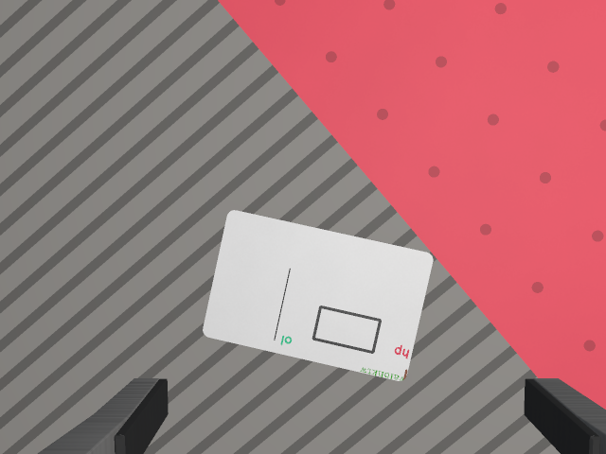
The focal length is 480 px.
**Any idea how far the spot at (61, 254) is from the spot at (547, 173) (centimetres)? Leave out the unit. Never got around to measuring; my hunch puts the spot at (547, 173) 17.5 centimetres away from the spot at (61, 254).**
20.3

